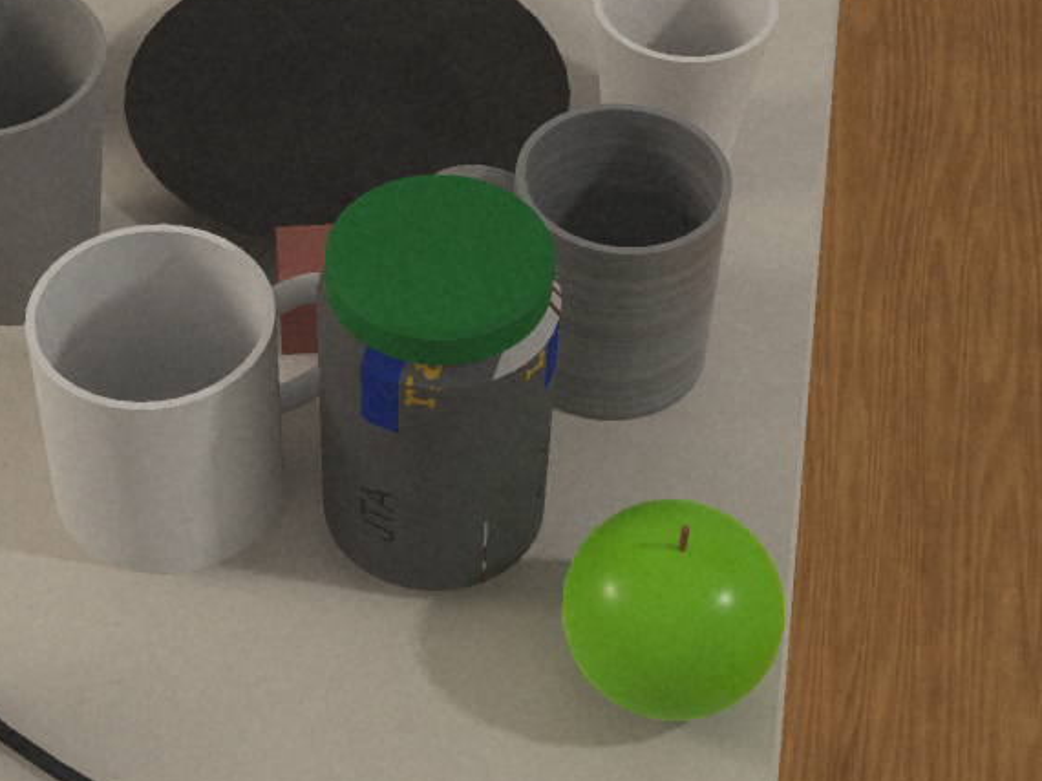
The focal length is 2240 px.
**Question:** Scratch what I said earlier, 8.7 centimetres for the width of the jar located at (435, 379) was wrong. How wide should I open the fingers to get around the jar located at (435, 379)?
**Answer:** 7.2 centimetres.

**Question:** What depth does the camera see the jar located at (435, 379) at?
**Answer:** 65.9 centimetres.

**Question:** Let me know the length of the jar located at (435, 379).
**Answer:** 13.9 centimetres.

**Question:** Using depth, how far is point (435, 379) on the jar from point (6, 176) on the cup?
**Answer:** 18.2 centimetres.

